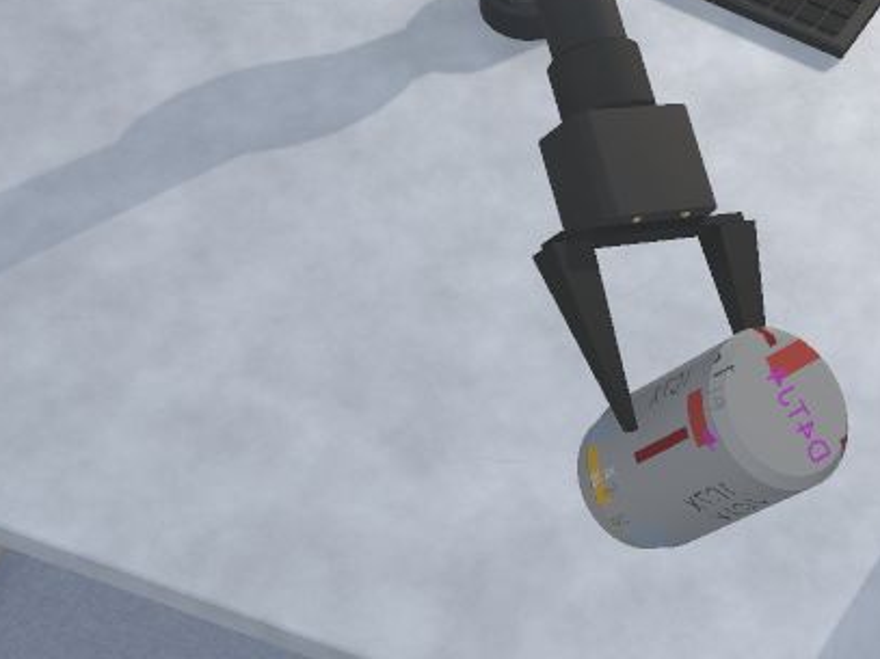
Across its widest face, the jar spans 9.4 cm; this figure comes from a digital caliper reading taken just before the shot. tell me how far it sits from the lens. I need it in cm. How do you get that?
True size = 9.4 cm (given)
Endpoints: (675, 370), (747, 515)
Size in pixels = sqrt((747 - 675)^2 + (515 - 370)^2) = 162 px
Focal length ≈ 2200 px
Depth = focal length * true size / size in pixels = 2200 * 9.4 / 162 = 127.7 cm
